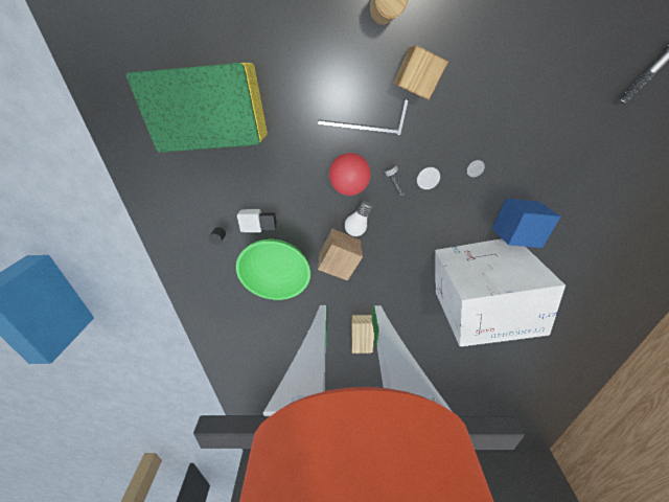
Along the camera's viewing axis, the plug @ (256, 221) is 33.1 cm out.
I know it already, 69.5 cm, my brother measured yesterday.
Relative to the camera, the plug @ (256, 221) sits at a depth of 69.5 cm.
